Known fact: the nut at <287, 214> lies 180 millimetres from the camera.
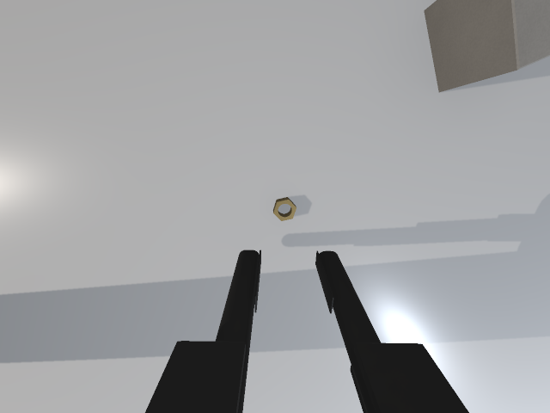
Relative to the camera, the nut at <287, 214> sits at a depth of 180 millimetres.
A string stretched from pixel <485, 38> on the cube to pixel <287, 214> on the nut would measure 156 millimetres.
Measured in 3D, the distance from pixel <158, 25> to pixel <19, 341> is 303 millimetres.
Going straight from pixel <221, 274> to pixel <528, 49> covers 240 millimetres.
